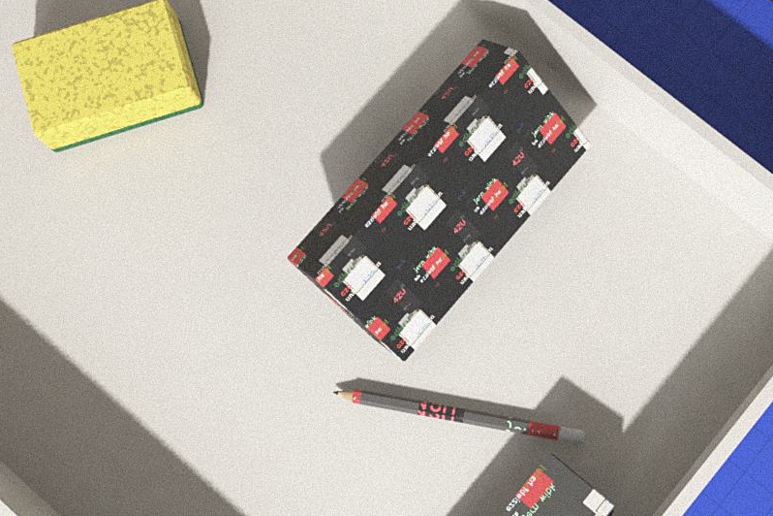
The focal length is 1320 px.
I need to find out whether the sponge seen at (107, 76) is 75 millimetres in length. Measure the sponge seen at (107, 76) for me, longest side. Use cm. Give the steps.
Distance ≈ 77.2 cm
Edge pixels: (26, 100), (188, 51)
Span in the image = √((188 - 26)² + (100 - 51)²) = 169 px
Actual span = distance × span in the image / focal length = 77.2 × 169 / 1320 = 9.9 cm
